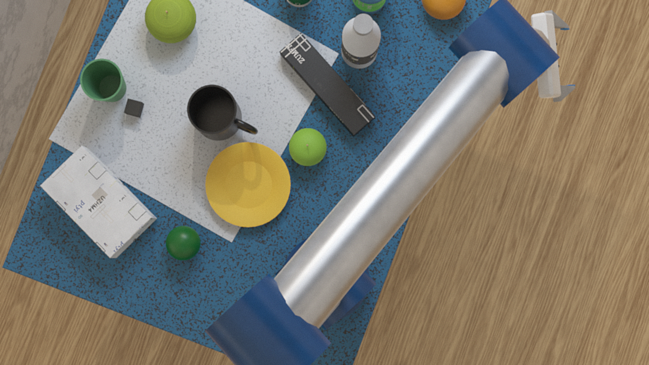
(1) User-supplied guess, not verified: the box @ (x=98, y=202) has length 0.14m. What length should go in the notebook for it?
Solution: about 0.17m
